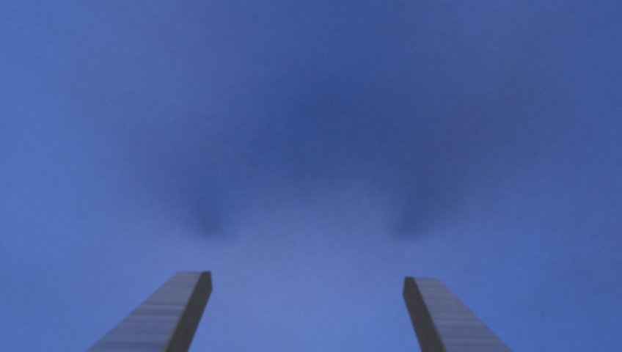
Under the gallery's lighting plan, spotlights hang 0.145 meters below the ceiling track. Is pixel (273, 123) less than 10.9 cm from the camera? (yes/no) yes
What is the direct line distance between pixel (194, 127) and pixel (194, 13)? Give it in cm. About 2.7 cm.
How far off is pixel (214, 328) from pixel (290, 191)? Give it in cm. Roughly 5.3 cm in a straight line.
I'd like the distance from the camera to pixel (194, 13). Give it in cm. 8.3 cm.
